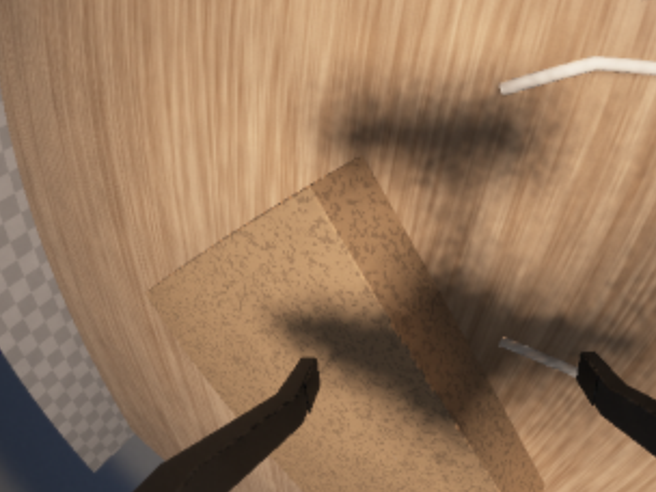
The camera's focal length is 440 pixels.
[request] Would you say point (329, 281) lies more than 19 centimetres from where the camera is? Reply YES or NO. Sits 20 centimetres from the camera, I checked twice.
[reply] YES
